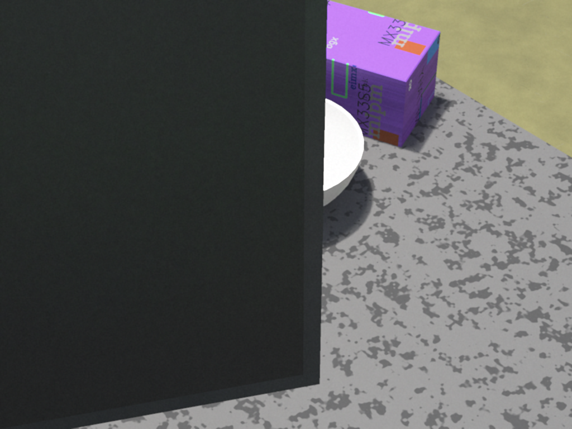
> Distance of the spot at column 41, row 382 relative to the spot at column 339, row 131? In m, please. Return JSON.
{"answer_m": 0.431}
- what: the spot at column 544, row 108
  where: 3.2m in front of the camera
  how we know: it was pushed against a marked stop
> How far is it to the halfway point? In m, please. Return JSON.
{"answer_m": 1.6}
